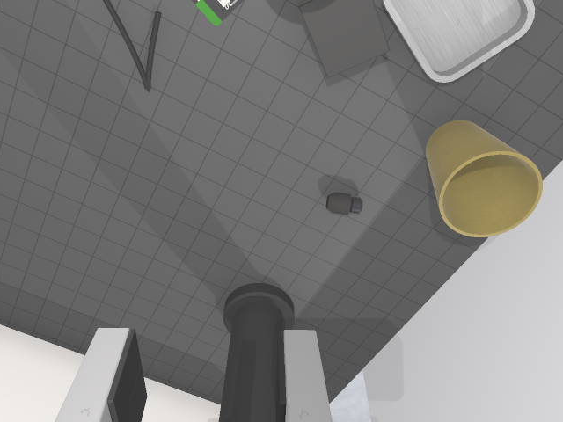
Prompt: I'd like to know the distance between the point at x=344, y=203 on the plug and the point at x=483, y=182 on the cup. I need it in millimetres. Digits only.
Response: 137

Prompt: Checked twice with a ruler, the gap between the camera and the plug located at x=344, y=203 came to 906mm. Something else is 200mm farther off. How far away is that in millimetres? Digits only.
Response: 1106

